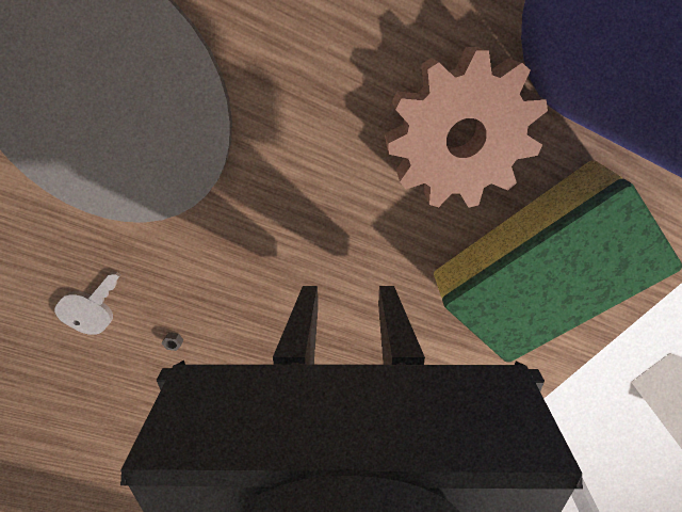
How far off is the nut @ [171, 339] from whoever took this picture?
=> 0.218 metres
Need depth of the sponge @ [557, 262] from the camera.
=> 0.16 metres
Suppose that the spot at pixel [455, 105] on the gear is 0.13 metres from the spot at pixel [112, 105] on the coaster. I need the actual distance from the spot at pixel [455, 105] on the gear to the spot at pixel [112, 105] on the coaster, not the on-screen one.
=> 0.13 metres
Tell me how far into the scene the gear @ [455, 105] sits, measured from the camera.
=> 0.137 metres
